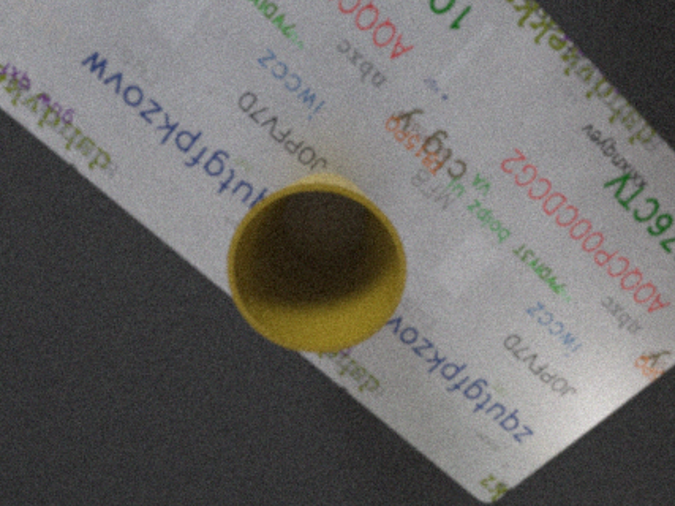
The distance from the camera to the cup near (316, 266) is 31.8 cm.
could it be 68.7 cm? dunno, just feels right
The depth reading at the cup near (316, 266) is 31.8 cm.
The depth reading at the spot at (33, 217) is 32.6 cm.
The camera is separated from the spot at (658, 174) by 31.2 cm.
